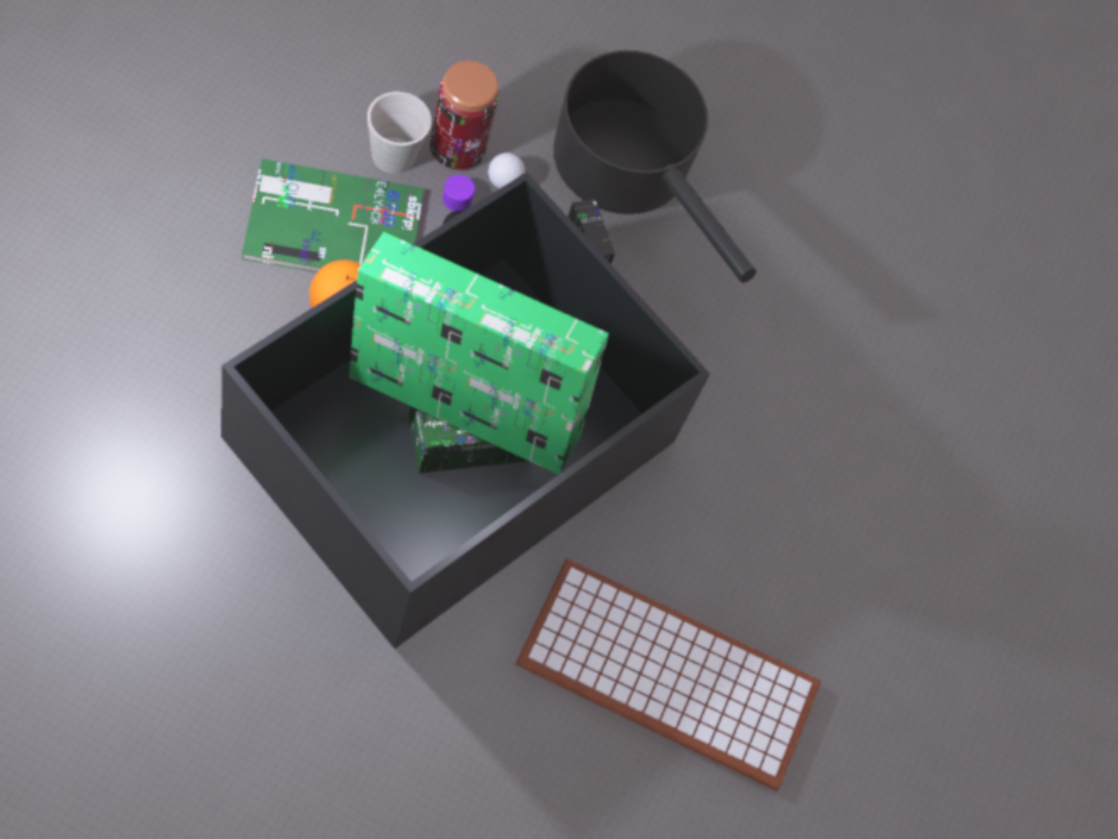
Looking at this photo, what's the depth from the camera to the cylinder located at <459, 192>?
approx. 2.17 m
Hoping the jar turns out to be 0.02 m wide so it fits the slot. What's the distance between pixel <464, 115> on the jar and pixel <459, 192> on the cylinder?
approx. 0.1 m
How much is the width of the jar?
approx. 0.06 m
